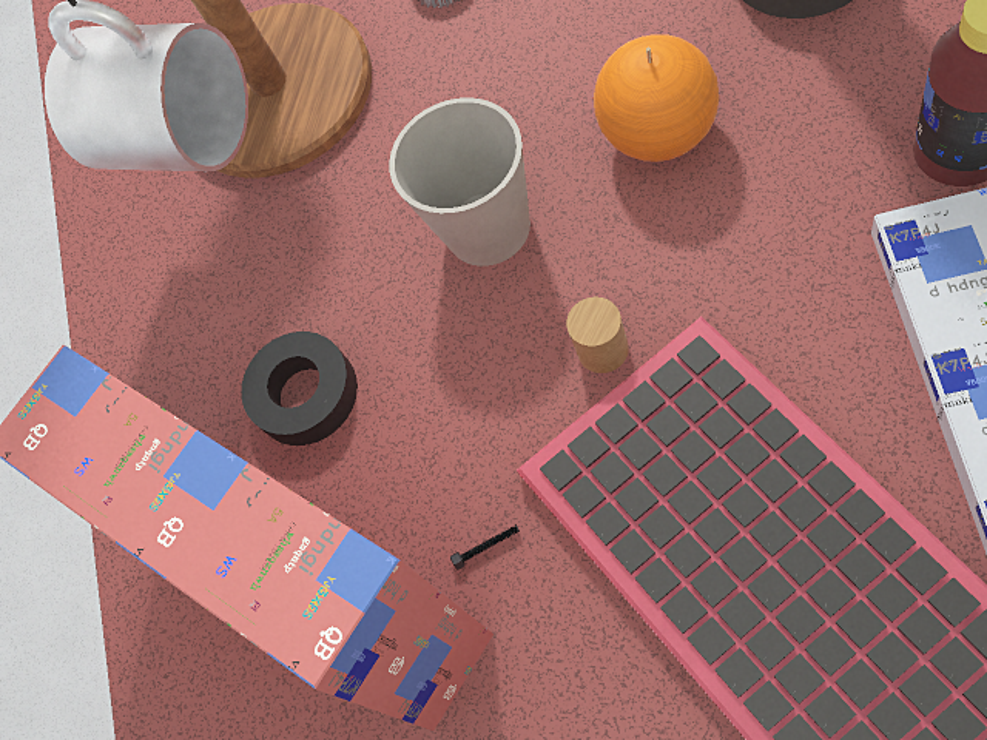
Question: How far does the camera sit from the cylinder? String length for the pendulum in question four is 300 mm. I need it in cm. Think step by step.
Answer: True size ≈ 4.2 cm
Endpoints: (586, 300), (610, 370)
Apparent size = √((610 - 586)² + (370 - 300)²) = 74 px
Focal length ≈ 1070 px
Distance = focal length × true size / apparent size = 1070 × 4.2 / 74 = 60.7 cm
